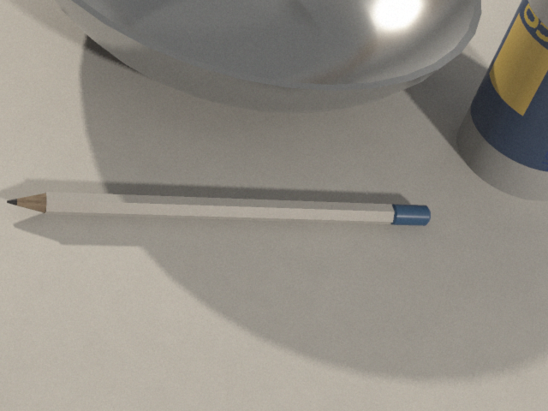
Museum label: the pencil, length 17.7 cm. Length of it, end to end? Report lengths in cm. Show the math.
Actual size ≈ 17.7 cm (your figure)
So the length is 17.7 cm.
